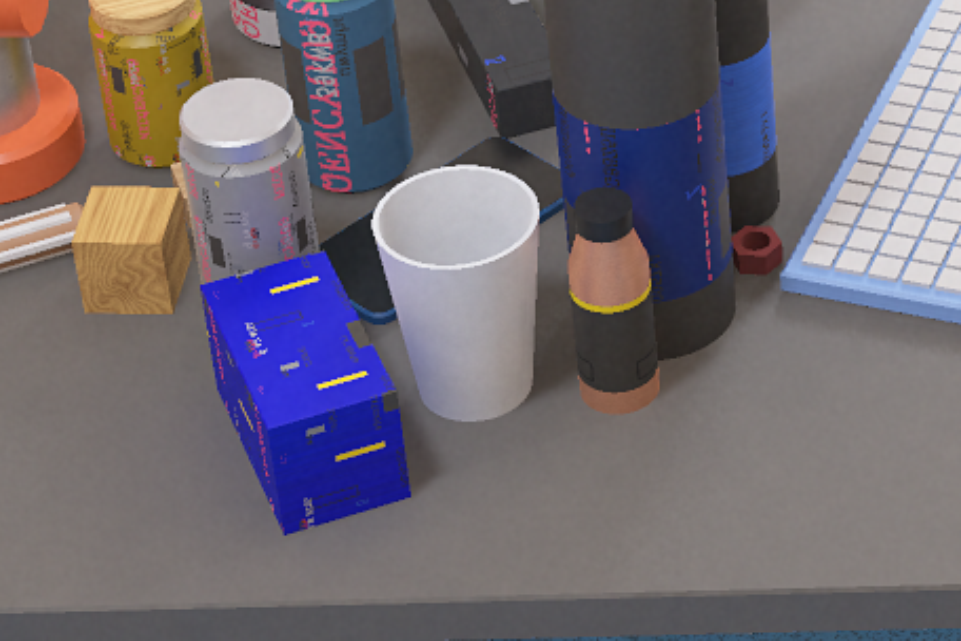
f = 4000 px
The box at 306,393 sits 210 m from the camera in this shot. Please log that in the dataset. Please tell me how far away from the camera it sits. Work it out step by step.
210 m can't be right, so I'll go by the picture.
Physical size ≈ 14.2 cm
Edges: (269, 266), (344, 514)
Size in pixels = √((344 - 269)² + (514 - 266)²) = 259 px
Depth = focal length × physical size / size in pixels = 4000 × 14.2 / 259 = 219.3 cm
